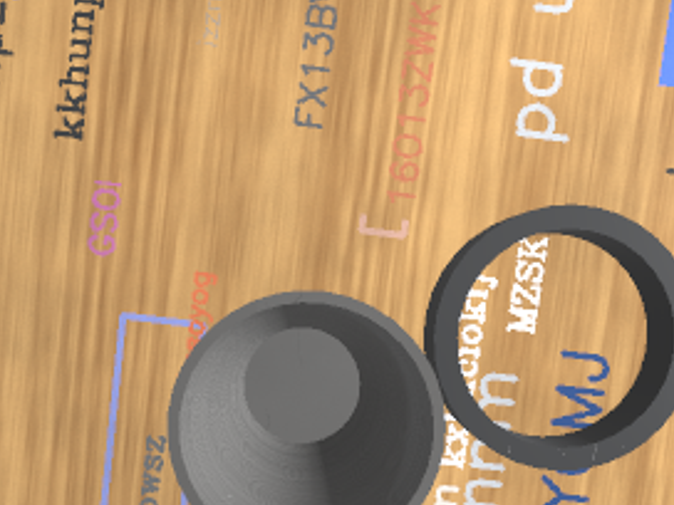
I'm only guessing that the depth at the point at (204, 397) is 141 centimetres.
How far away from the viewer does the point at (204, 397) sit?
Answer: I'd estimate 24.1 centimetres.
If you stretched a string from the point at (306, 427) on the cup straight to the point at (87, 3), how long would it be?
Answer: Looks like 17 centimetres.
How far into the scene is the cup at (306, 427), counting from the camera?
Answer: Roughly 31.5 centimetres.
